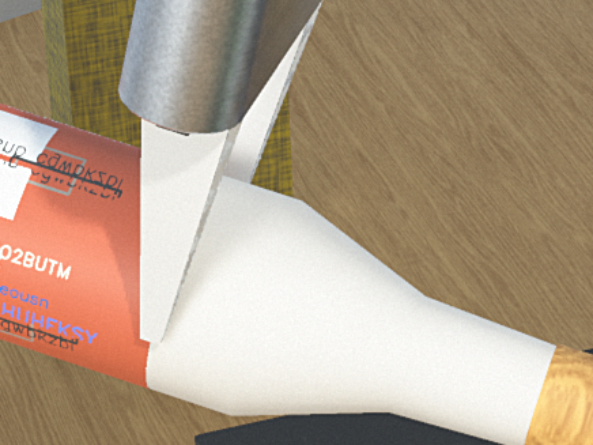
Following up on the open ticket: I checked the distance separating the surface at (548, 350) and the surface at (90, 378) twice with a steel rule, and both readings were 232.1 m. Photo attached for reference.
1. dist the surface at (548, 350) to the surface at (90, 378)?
I think there's been a mix-up: it looks like 232.1 cm, not 232.1 m.
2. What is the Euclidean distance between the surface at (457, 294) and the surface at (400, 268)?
Roughly 8 cm in a straight line.
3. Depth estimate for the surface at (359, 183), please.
The depth is 342.6 cm.
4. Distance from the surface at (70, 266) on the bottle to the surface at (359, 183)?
~263.2 cm
